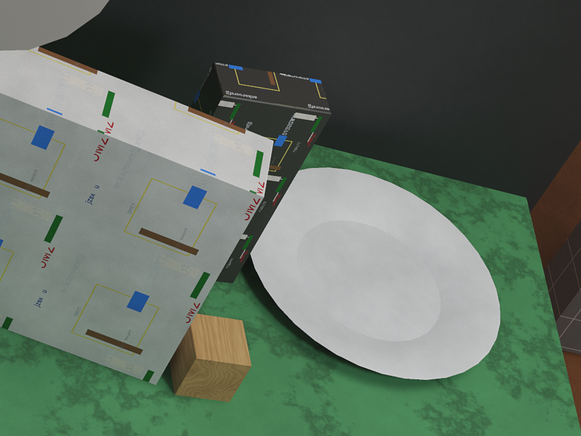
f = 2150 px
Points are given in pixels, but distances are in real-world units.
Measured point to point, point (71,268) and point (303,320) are 0.22 m apart.
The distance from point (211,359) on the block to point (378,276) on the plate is 0.23 m.
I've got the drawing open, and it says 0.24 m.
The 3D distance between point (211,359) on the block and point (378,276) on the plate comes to 0.24 m.
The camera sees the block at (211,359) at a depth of 1.53 m.
